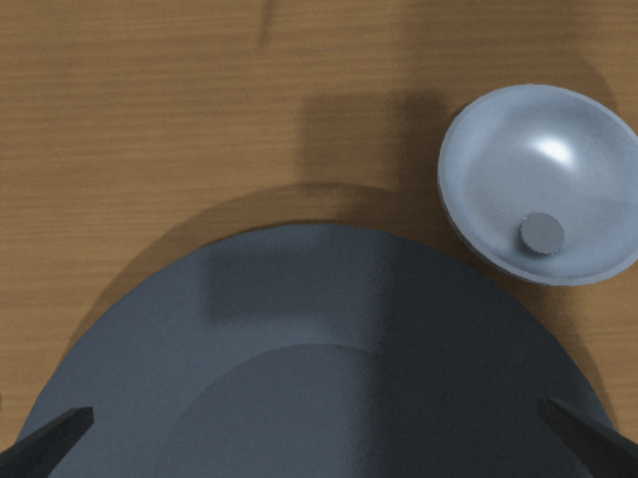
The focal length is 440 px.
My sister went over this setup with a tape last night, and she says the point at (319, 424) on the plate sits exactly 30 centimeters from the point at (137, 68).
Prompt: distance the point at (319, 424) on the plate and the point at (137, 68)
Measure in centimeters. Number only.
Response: 30

